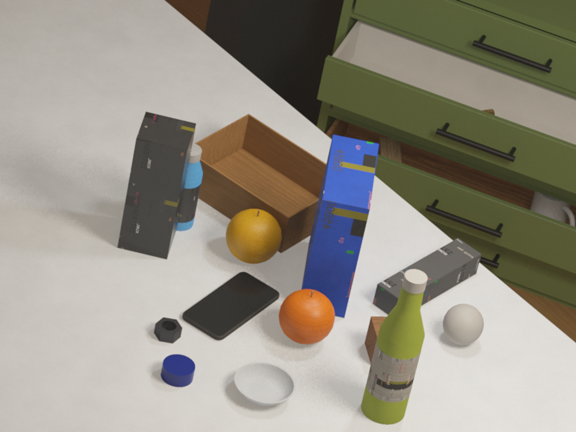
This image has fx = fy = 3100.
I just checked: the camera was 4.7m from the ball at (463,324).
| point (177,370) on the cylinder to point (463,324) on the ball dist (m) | 0.46 |
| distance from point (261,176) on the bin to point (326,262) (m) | 0.35 |
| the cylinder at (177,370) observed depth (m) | 4.55 |
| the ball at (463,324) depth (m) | 4.7 |
